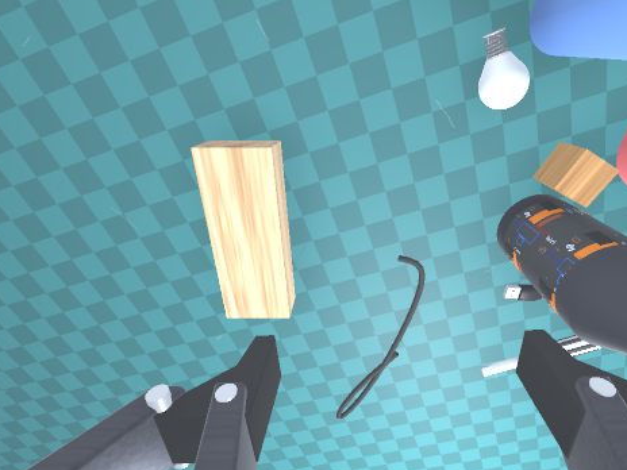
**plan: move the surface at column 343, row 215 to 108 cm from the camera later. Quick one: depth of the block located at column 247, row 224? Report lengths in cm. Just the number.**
25

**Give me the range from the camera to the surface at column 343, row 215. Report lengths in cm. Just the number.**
27

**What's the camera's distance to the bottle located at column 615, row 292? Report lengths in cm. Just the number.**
15

